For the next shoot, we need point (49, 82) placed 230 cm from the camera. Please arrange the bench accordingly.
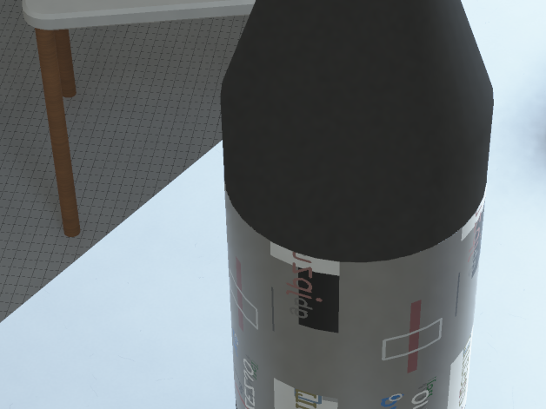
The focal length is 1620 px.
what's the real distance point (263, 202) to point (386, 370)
5.4 cm
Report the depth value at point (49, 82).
251.7 cm
